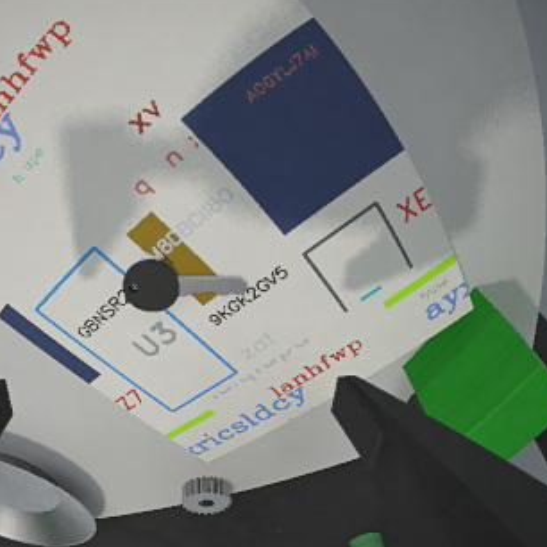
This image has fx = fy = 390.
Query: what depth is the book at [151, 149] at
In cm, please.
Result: 11.4 centimetres
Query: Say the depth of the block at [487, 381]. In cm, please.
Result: 15 centimetres
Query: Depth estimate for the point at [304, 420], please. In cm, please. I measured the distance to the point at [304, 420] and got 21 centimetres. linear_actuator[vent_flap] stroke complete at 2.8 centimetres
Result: 21 centimetres
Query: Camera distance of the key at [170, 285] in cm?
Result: 13.5 centimetres
